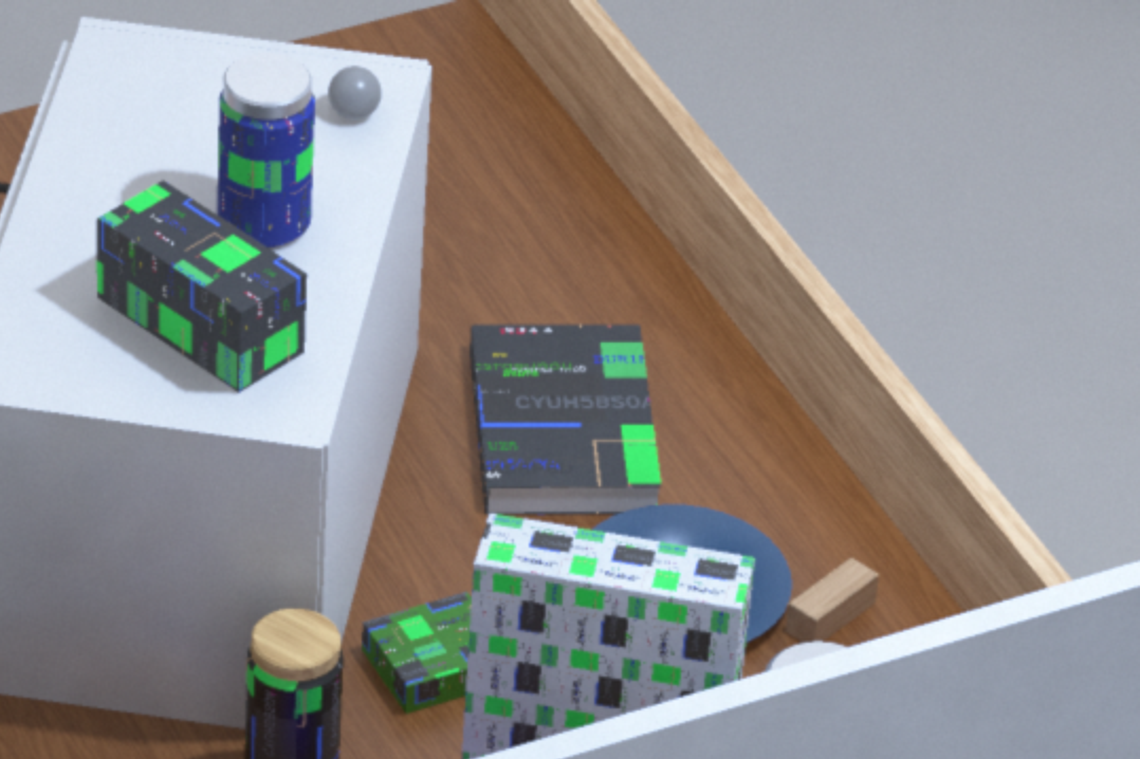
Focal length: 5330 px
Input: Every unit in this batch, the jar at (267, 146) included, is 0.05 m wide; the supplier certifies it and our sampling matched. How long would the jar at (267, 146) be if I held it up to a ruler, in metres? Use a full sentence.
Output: The longest visible dimension of the jar at (267, 146) is 0.1 m.
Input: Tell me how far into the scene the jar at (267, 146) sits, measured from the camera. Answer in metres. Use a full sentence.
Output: In camera coordinates, the jar at (267, 146) has a depth of 2.85 m.
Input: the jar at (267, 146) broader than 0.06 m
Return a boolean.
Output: false
